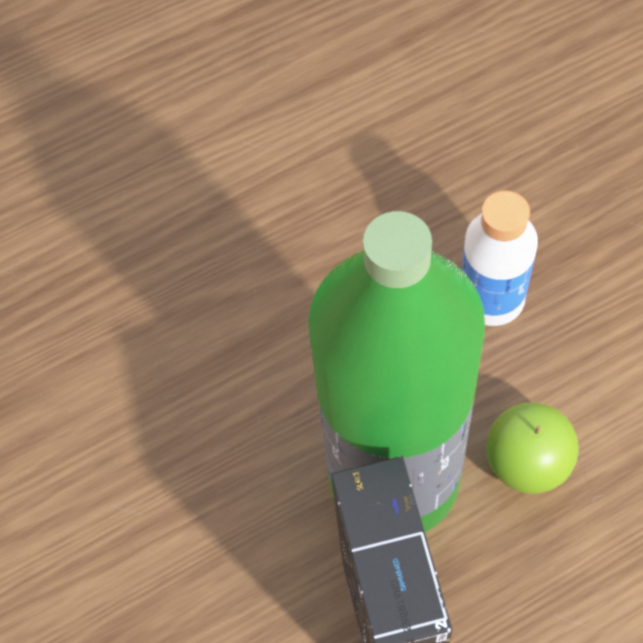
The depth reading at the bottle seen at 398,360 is 22 inches.
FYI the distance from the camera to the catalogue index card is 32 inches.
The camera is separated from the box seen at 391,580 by 23 inches.
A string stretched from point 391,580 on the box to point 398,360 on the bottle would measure 4 inches.
